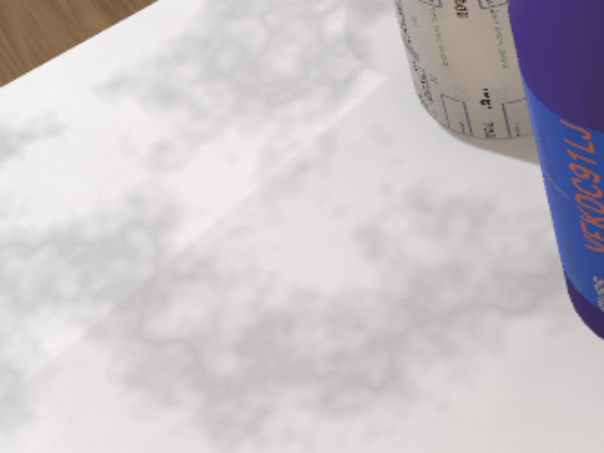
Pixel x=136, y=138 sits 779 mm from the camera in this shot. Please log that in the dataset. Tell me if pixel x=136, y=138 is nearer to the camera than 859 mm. Yes
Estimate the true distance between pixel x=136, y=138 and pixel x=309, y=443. 106 mm
